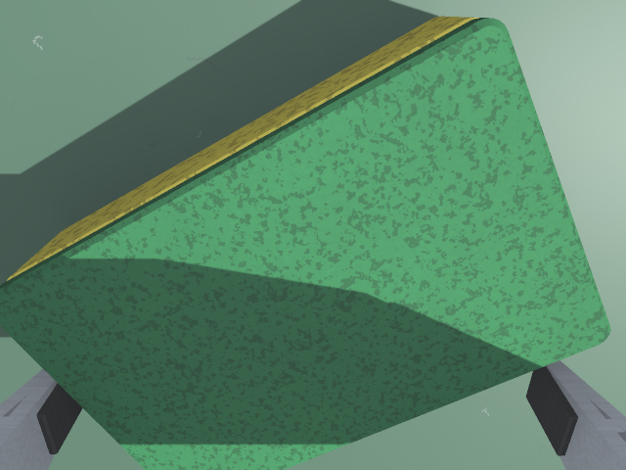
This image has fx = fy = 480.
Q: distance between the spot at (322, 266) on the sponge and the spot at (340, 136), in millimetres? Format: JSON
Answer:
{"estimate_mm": 23}
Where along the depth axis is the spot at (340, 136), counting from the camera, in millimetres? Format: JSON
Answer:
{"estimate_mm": 75}
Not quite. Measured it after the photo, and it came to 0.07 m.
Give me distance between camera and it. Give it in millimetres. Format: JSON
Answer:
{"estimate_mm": 70}
